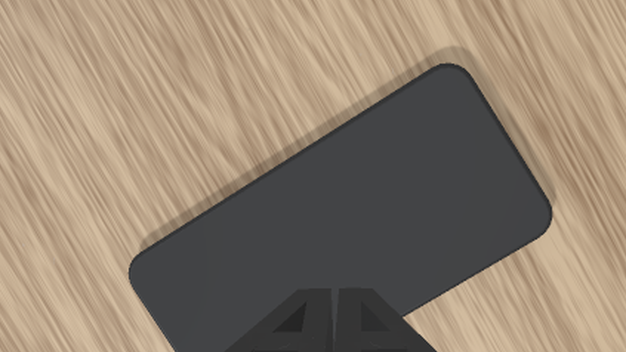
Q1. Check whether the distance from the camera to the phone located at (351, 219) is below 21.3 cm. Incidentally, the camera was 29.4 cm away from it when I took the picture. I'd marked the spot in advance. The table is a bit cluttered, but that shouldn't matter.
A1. No

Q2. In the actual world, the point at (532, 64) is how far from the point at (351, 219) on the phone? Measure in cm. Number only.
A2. 10.4

